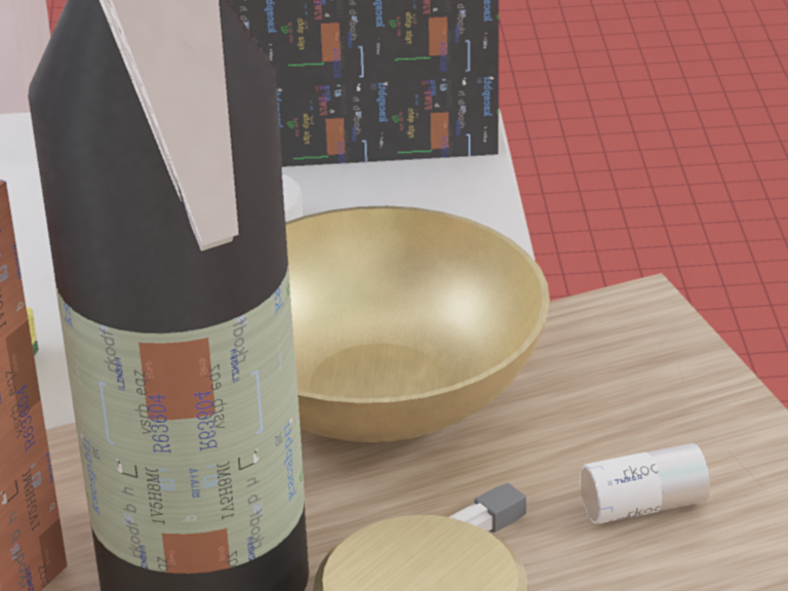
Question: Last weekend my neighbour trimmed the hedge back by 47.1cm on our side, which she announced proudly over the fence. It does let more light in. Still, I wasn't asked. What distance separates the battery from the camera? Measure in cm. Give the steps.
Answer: Actual span: about 5.4 cm
Endpoints: (582, 495), (707, 471)
Span in pixels = sqrt((707 - 582)^2 + (495 - 471)^2) = 127 px
Focal length: about 2150 px
Depth = focal length * actual span / span in pixels = 2150 * 5.4 / 127 = 91.4 cm
